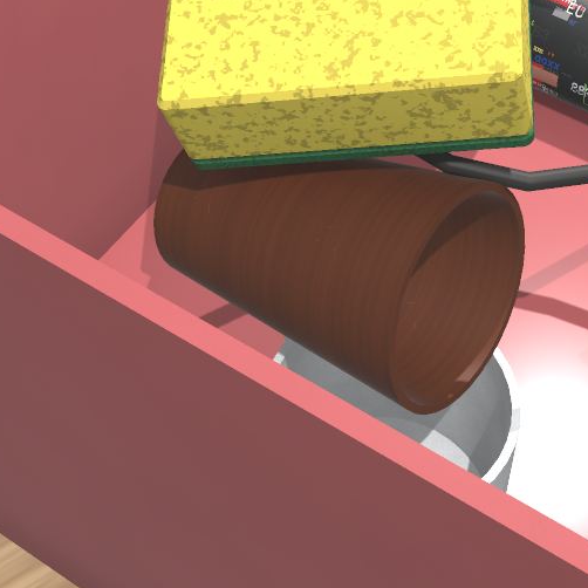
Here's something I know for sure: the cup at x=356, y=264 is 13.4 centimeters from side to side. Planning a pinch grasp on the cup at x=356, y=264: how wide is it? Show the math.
Real size ~ 13.4 cm, as given
So the width is 13.4 cm.
